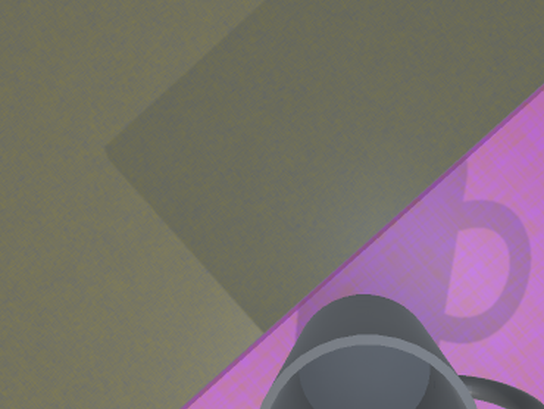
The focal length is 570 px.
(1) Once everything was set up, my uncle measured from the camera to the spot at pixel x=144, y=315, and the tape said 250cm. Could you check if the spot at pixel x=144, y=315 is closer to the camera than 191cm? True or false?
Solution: false
